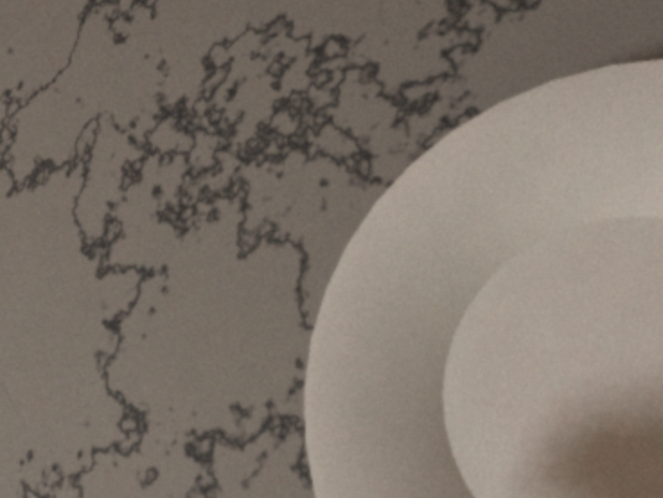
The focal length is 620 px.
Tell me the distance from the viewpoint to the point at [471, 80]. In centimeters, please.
The point at [471, 80] has a depth from the camera of 16.8 cm.

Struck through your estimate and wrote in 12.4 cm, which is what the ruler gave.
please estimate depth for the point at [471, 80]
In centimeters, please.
The camera depth at the point at [471, 80] is 12.4 cm.

